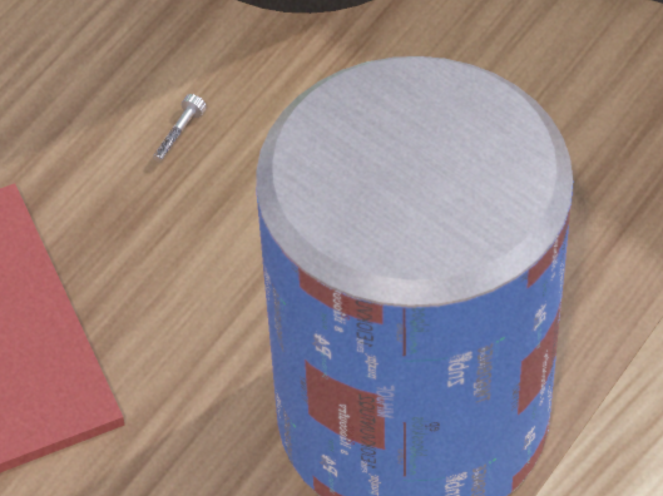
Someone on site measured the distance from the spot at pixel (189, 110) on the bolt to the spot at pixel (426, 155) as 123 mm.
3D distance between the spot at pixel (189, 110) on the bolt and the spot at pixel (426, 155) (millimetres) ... 123
